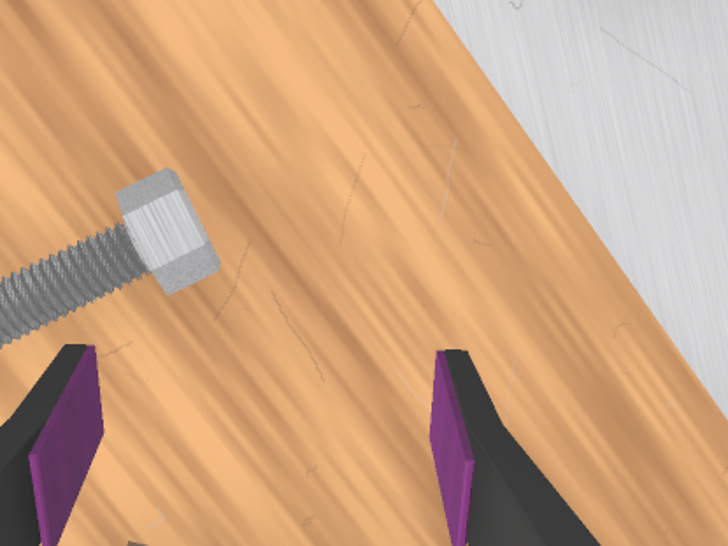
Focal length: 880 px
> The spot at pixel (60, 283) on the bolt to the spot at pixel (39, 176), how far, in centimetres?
approx 3.4 centimeters
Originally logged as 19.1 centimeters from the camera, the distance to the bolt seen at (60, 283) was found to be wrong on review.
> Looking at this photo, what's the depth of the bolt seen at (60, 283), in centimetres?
20.9 centimeters from the camera.
